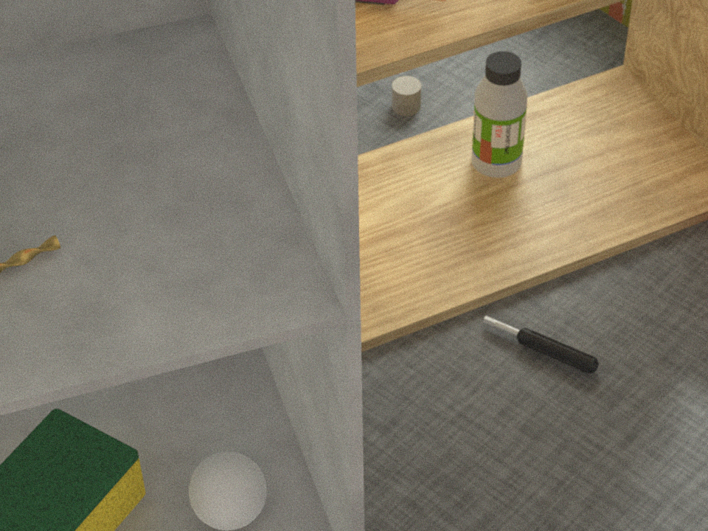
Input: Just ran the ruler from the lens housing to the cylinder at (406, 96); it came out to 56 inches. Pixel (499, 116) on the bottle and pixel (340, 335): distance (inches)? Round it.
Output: approximately 26 inches
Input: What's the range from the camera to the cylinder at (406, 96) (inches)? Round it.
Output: 56 inches
